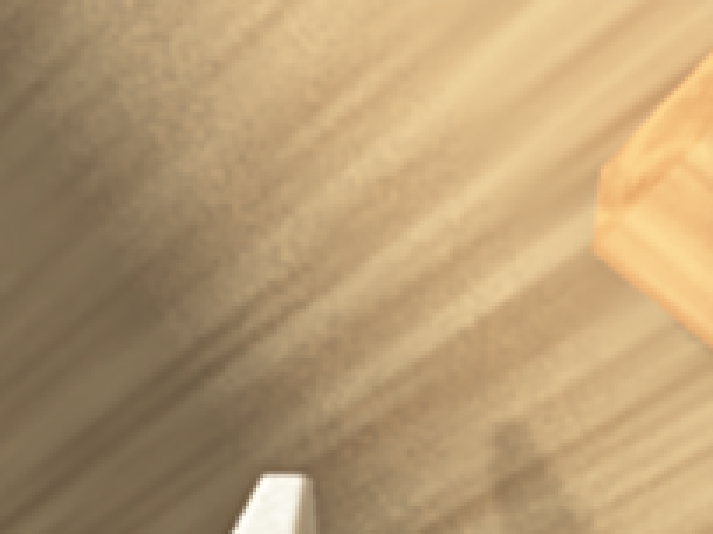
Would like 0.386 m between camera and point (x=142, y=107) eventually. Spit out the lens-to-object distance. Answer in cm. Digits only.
16

